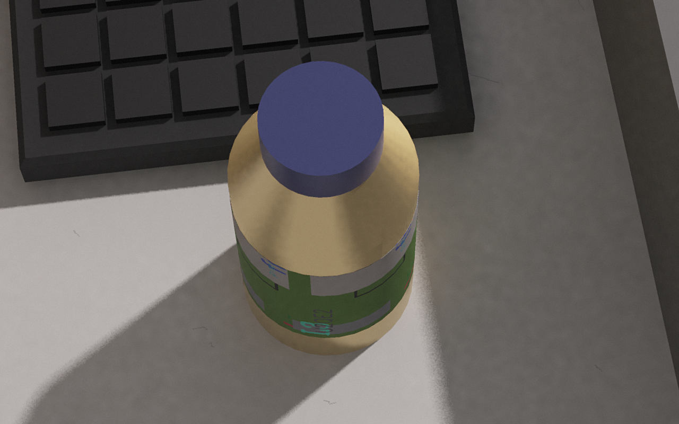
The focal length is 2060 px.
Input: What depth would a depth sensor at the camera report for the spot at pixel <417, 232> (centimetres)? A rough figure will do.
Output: about 59 centimetres
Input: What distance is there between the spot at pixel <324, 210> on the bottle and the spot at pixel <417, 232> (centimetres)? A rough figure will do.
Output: about 9 centimetres
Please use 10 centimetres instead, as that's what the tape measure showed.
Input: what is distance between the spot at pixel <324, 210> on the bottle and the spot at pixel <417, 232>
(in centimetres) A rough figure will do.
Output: 10 centimetres
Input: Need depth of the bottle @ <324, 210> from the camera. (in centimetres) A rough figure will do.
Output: about 53 centimetres
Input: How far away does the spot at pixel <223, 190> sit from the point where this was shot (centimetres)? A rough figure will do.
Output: about 63 centimetres
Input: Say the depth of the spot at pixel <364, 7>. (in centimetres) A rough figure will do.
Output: about 64 centimetres
